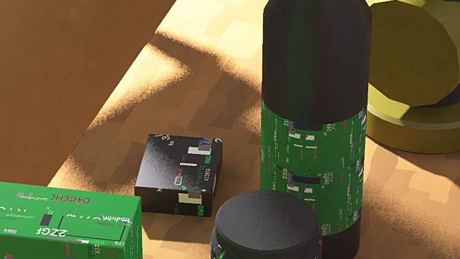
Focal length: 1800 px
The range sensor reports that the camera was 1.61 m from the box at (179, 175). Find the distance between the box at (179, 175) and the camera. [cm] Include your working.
Depth ≈ 161.0 cm, as given
So the depth is 161.0 cm.
